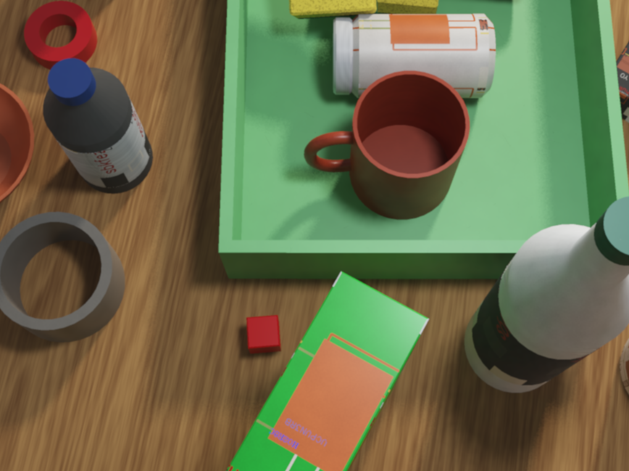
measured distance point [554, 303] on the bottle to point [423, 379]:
221 mm
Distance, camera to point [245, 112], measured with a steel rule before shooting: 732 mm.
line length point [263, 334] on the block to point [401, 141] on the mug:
185 mm
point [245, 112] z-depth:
732 mm
